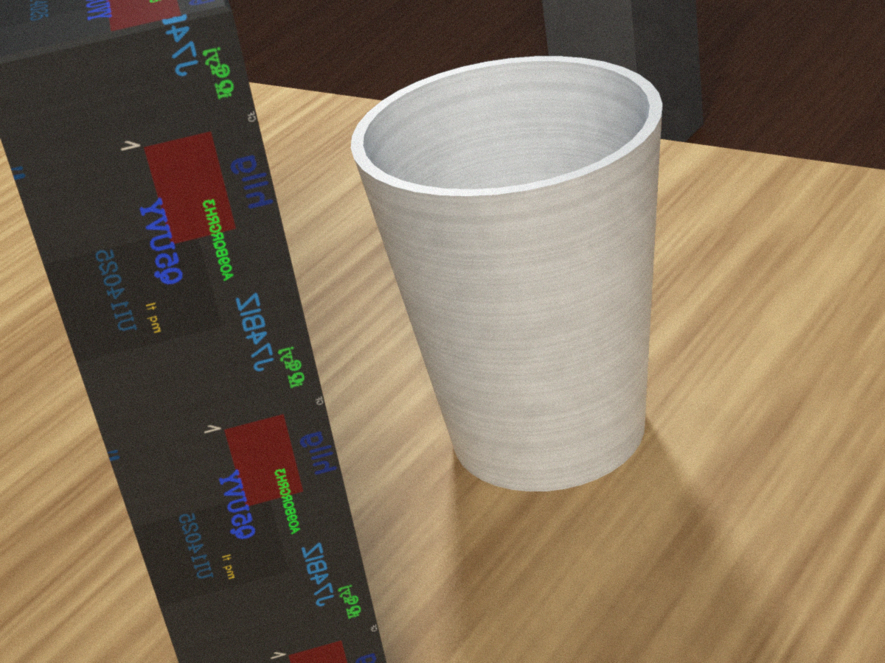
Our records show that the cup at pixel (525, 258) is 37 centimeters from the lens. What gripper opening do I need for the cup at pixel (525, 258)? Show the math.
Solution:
Depth = 37.0 cm, as given
Edge pixels: (391, 265), (652, 279)
Size in the image = sqrt((652 - 391)^2 + (279 - 265)^2) = 261 px
Focal length: about 1510 px
Physical size = depth * size in the image / focal length = 37.0 * 261 / 1510 = 6.4 cm
